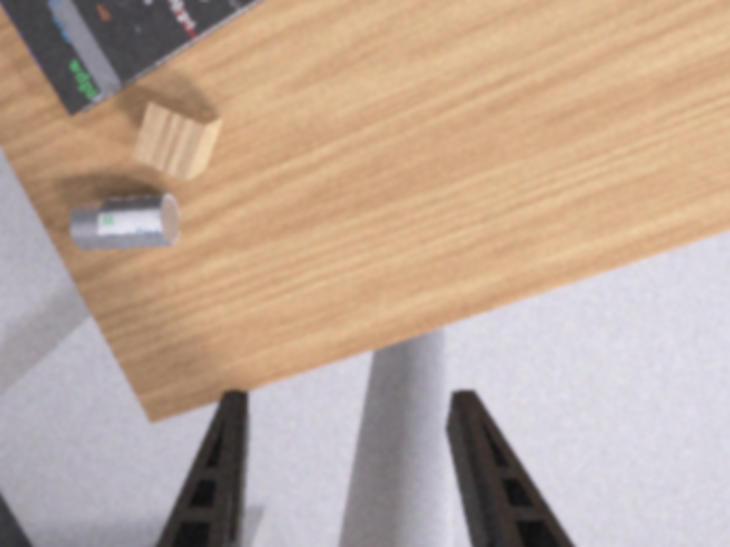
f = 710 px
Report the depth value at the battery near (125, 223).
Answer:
Approximately 43cm.
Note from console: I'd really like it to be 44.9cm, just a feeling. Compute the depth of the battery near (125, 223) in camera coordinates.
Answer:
Approximately 43cm.
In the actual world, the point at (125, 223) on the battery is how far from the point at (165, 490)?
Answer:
Approximately 133.7cm.
